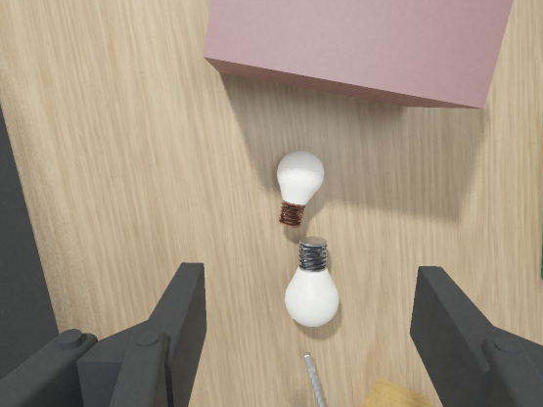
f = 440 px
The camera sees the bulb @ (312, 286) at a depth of 254 mm.
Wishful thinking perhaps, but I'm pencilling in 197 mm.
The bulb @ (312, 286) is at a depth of 254 mm.
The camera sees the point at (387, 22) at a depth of 168 mm.
